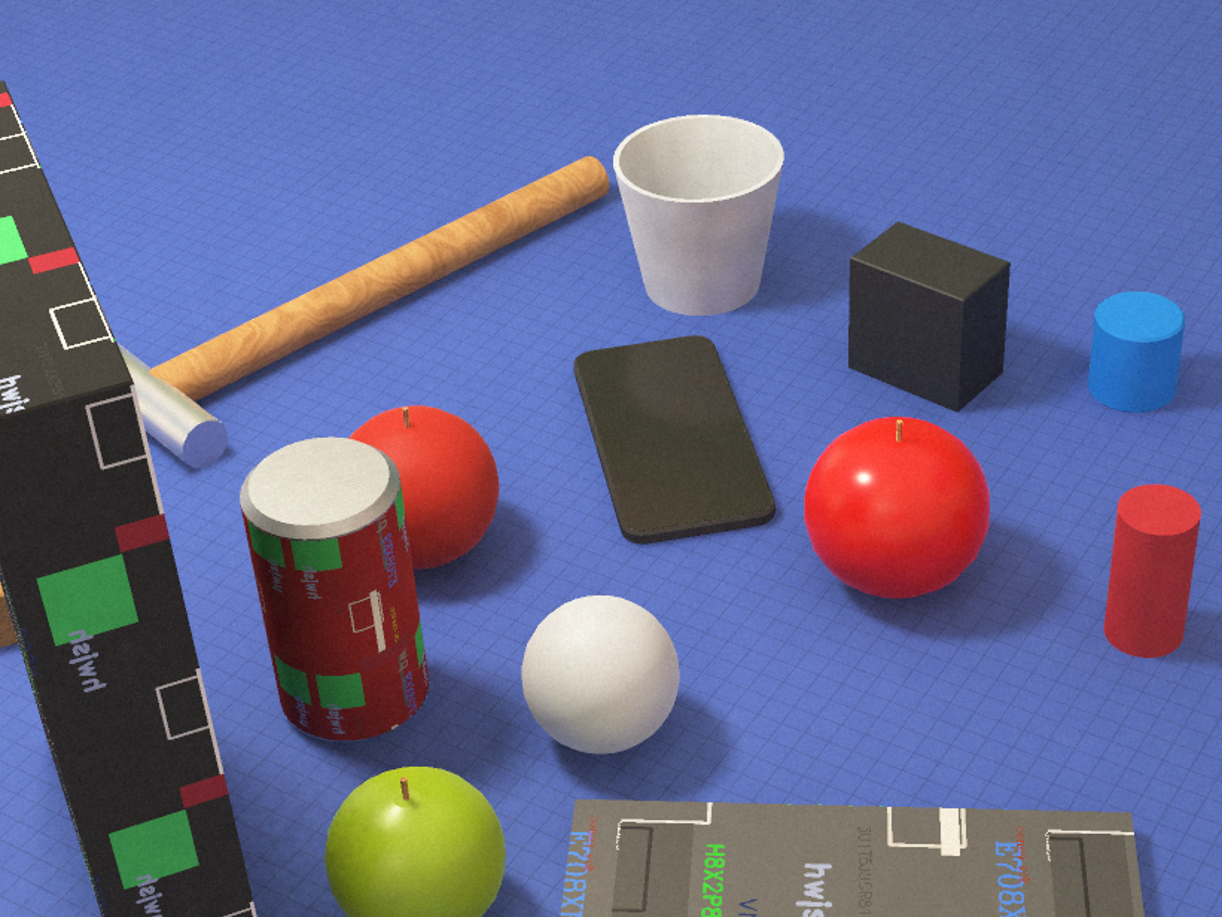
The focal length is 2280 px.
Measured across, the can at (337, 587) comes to 64 mm.
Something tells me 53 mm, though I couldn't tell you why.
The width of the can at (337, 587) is 64 mm.
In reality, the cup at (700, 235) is 79 mm wide.
